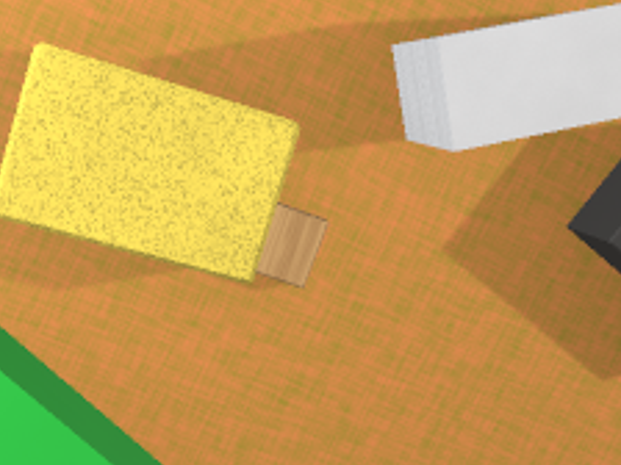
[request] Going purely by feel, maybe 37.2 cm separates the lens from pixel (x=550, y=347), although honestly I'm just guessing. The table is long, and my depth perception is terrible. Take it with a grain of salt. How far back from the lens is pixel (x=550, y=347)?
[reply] 34.3 cm
